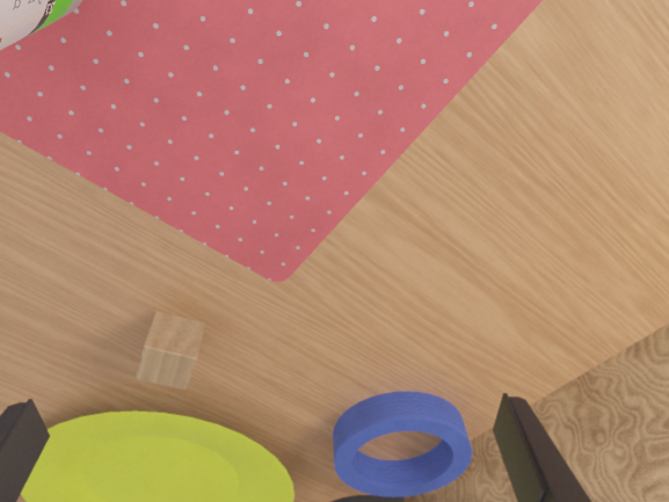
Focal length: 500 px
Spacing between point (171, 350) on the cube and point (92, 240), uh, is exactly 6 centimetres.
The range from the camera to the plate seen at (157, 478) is 32 centimetres.
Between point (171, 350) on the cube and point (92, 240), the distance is 6 centimetres.
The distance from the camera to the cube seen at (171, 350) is 22 centimetres.
